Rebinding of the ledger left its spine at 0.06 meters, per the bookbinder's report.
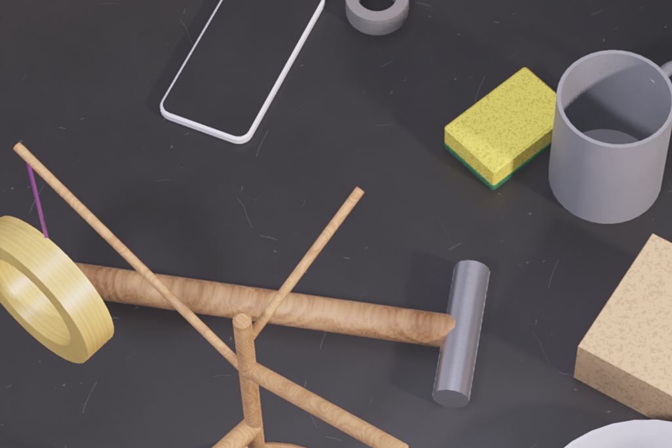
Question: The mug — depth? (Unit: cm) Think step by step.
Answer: Actual span ≈ 8.6 cm
Edge pixels: (553, 126), (667, 146)
Span in pixels = √((667 − 553)² + (146 − 126)²) = 116 px
Focal length ≈ 2290 px
Depth = focal length × actual span / span in pixels = 2290 × 8.6 / 116 = 169.8 cm
